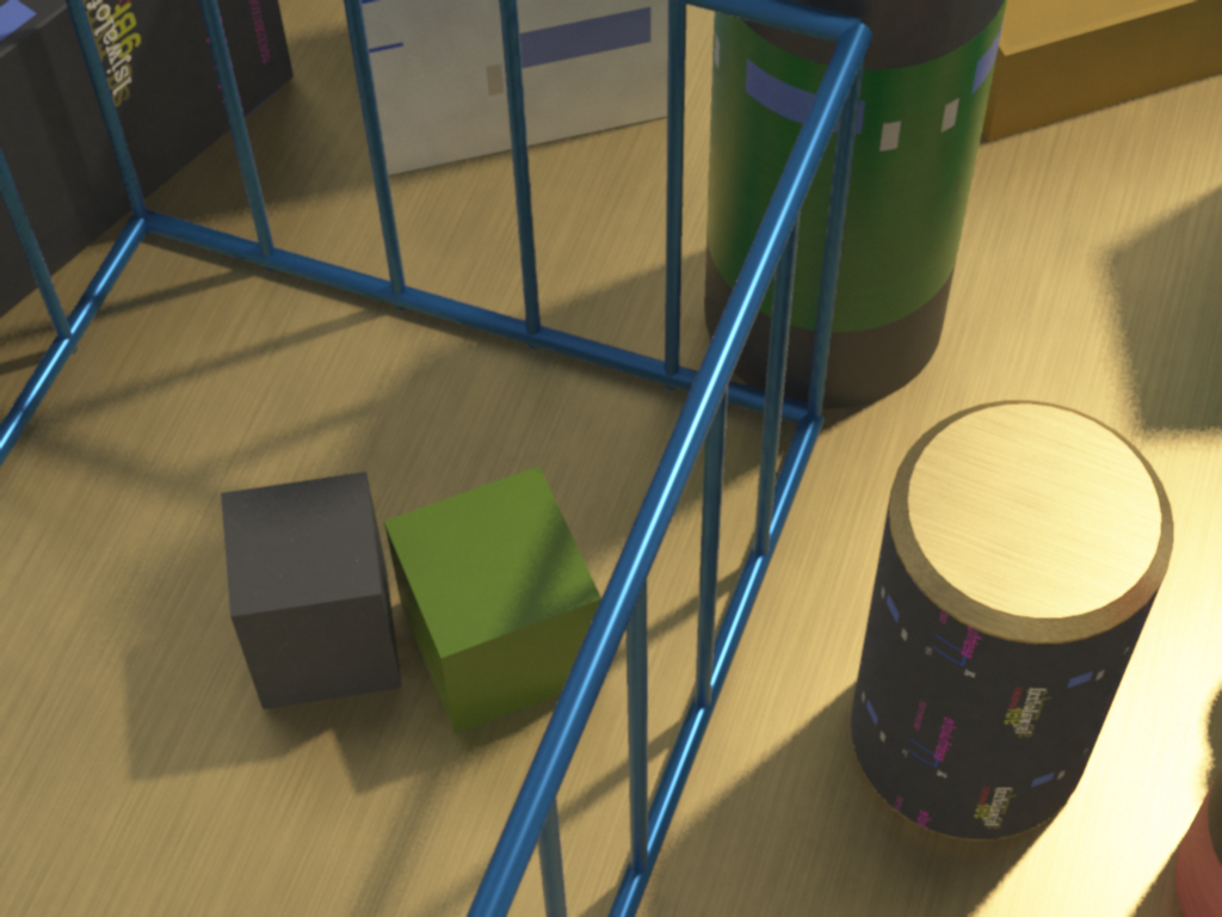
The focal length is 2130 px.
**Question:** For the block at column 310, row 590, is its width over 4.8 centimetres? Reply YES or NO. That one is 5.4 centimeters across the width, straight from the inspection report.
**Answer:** YES

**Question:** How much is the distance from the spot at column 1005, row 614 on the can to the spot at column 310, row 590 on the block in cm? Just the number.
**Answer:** 24.3

